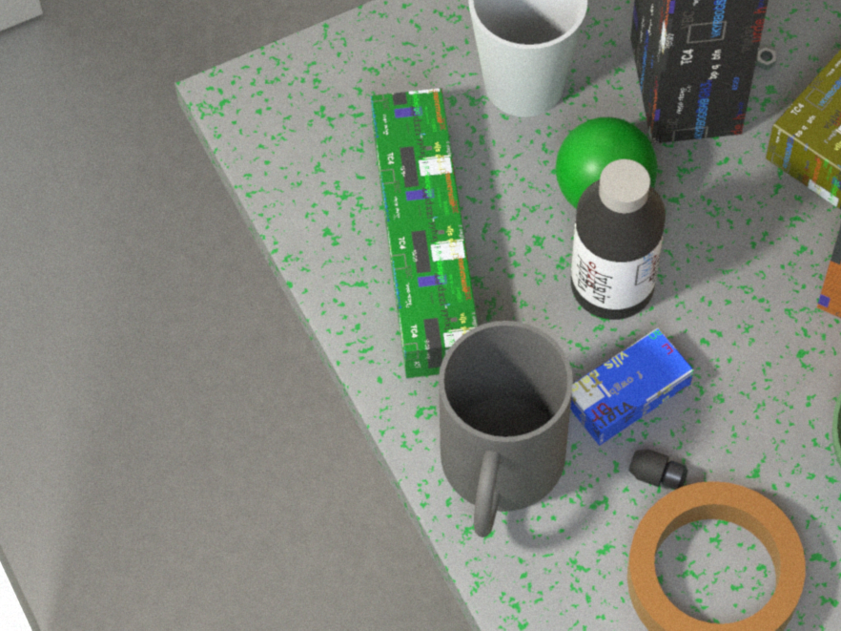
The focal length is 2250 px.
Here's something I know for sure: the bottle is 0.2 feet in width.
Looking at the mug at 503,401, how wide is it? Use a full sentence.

The mug at 503,401 measures 0.3 feet across.

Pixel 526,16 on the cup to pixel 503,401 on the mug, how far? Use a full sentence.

Measured point to point, pixel 526,16 on the cup and pixel 503,401 on the mug are 1 foot apart.

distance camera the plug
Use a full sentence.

Seen from the camera, the plug lies at a depth of 5.1 feet.

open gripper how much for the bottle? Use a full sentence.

The width across the bottle works out to 0.2 feet.

